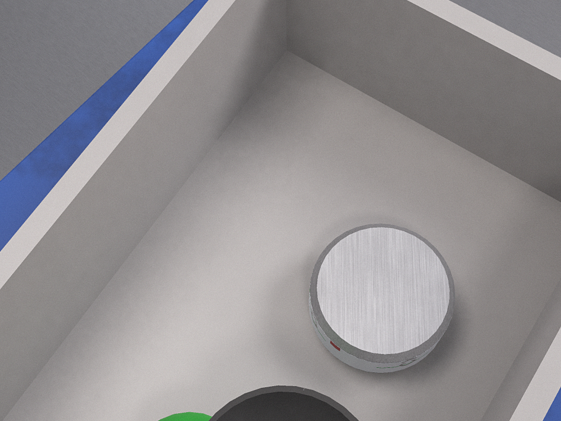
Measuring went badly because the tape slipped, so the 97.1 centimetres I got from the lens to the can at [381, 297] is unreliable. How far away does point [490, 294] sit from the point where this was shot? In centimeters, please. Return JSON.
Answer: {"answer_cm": 54.1}
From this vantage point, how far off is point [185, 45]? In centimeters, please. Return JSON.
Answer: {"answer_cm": 47.5}
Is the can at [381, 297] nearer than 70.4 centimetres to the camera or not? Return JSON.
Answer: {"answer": true}
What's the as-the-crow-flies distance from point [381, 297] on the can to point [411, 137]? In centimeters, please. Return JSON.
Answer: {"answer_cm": 13.1}
